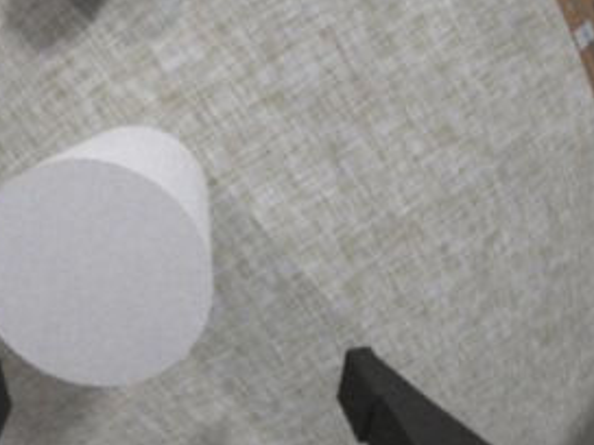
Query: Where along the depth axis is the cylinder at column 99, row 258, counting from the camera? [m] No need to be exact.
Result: 0.09 m.
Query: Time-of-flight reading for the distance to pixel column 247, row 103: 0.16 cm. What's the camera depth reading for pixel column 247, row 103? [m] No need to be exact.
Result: It looks closer to 0.16 m, so I'd double-check that 0.16 cm.
